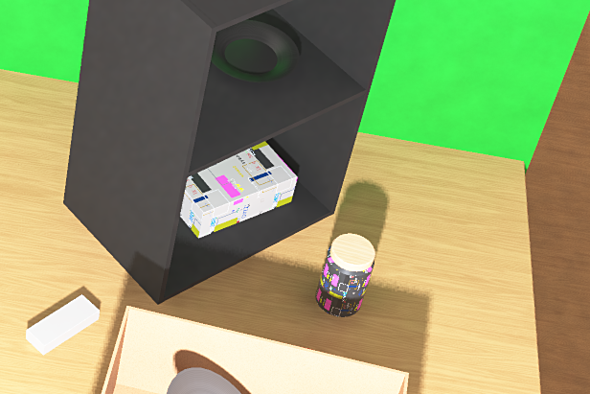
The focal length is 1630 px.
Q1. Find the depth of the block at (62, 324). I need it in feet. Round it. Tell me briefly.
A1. Roughly 8 feet.

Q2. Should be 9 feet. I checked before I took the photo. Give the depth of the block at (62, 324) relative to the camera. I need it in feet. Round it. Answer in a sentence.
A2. The depth is 9 feet.

